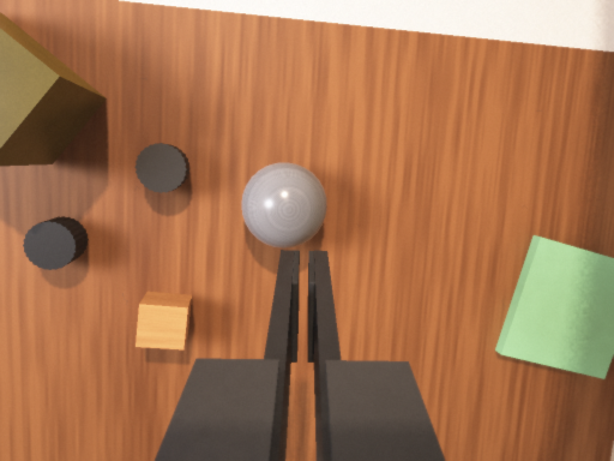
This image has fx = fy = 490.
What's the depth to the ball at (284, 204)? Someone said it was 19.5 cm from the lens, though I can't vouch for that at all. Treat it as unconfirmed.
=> Along the camera's viewing axis, the ball at (284, 204) is 22.4 cm out.
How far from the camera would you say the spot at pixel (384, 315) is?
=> The z-distance from the camera to the spot at pixel (384, 315) is 28.5 cm.
